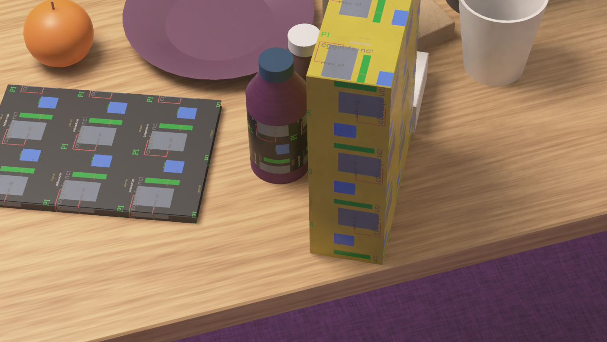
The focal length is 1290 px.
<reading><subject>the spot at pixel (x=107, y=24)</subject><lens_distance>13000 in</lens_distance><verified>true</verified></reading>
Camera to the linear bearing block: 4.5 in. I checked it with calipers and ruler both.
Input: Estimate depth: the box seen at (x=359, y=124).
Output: 39 in
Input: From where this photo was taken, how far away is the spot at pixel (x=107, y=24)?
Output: 13000 in can't be right. It looks like about 52.1 in.
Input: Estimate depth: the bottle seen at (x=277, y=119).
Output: 43.9 in
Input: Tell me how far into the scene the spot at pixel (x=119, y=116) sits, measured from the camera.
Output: 48.3 in
